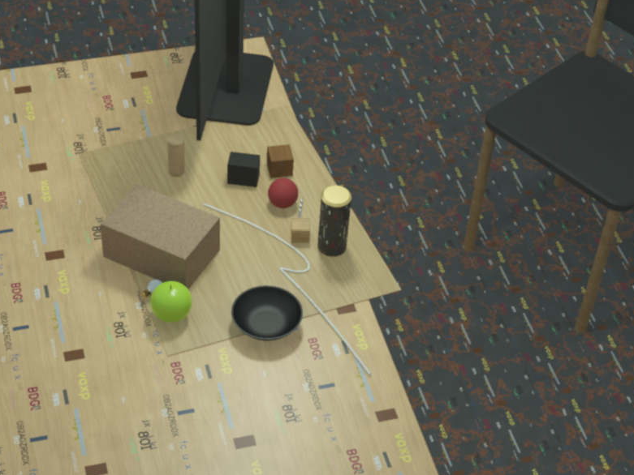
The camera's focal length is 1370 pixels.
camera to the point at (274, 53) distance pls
About 13.8 ft
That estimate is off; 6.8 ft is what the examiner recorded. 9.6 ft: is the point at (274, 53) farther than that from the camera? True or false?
False
